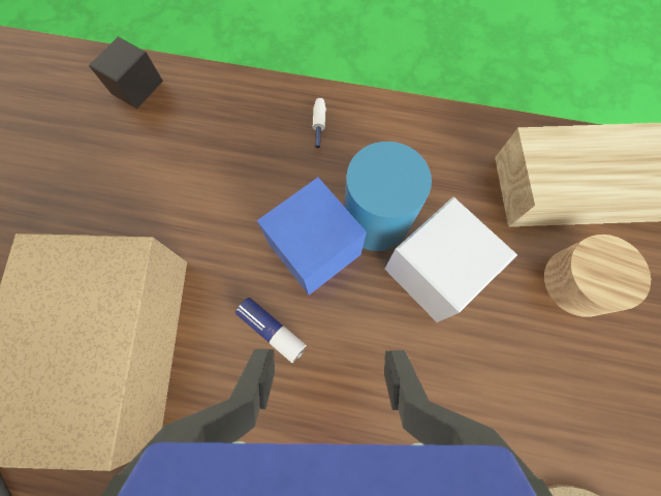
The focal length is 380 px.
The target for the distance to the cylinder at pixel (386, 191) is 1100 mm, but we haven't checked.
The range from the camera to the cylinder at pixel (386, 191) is 216 mm.
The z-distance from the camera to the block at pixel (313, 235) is 226 mm.
